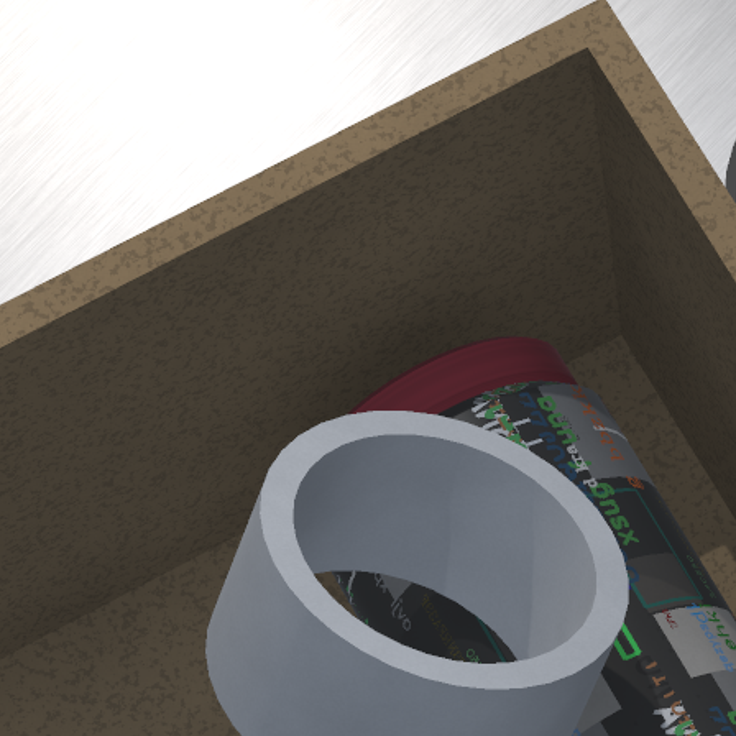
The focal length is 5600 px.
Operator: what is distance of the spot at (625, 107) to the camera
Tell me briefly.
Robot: Along the camera's viewing axis, the spot at (625, 107) is 1.4 meters out.
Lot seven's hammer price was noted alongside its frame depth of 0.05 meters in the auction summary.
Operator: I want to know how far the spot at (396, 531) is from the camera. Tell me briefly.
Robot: The spot at (396, 531) has a depth from the camera of 1.4 meters.
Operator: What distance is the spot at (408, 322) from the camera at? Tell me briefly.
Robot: The spot at (408, 322) sits 1.4 meters from the camera.
